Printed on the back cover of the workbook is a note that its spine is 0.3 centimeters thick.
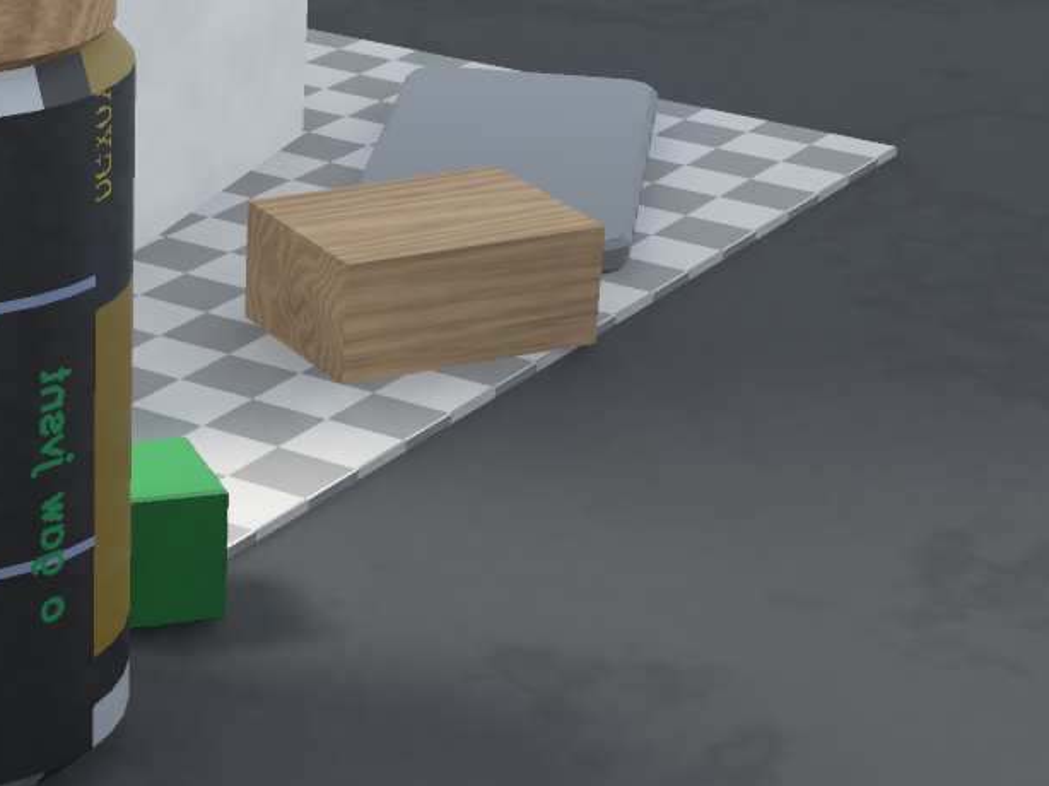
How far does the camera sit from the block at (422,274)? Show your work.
Actual span ≈ 8.0 cm
Endpoints: (246, 299), (601, 250)
Apparent span = √((601 − 246)² + (299 − 250)²) = 358 px
Focal length ≈ 3060 px
Depth = focal length × actual span / apparent span = 3060 × 8.0 / 358 = 68.4 cm
